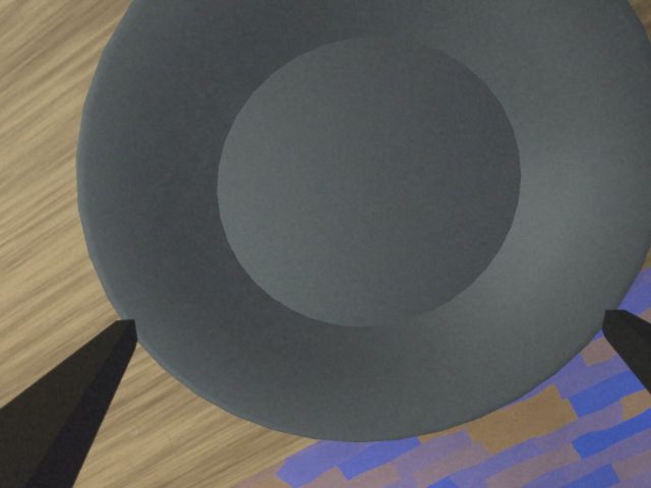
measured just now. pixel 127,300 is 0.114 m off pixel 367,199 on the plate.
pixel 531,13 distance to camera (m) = 0.215
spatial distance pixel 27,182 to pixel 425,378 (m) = 0.206
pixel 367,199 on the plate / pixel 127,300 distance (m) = 0.114
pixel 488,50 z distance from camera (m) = 0.229
